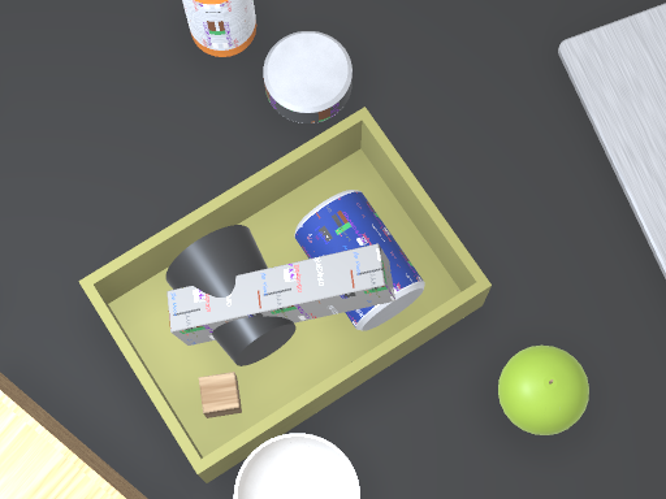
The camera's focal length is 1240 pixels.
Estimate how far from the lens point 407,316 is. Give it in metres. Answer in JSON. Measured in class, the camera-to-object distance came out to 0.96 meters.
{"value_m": 0.96}

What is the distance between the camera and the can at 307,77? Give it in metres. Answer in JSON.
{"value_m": 0.988}

